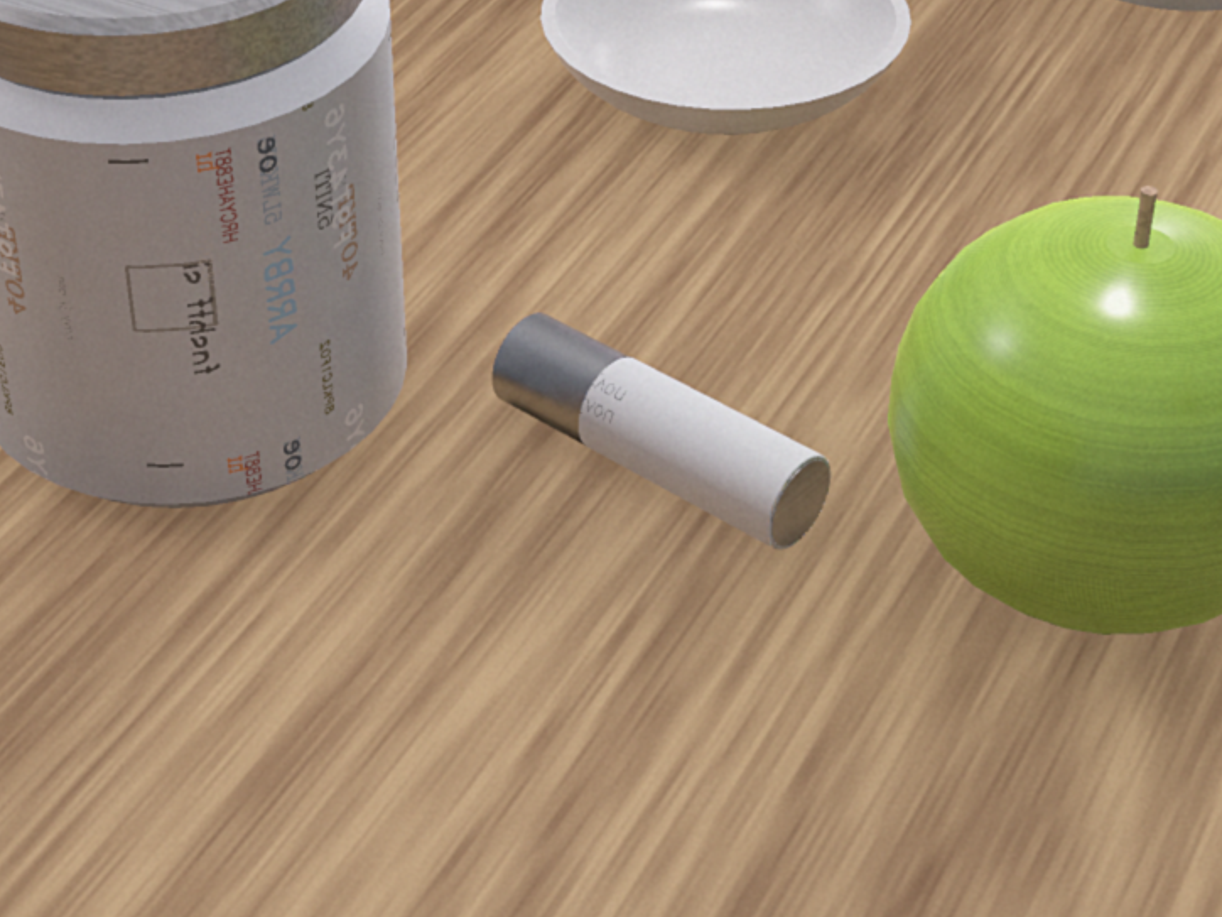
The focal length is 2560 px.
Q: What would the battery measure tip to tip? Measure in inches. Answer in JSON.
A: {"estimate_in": 2.6}
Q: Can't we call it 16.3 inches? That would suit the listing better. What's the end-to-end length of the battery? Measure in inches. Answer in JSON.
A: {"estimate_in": 2.6}
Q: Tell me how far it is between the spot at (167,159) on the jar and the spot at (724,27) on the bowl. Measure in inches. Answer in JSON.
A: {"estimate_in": 8.4}
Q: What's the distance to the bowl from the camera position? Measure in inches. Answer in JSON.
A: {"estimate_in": 23.3}
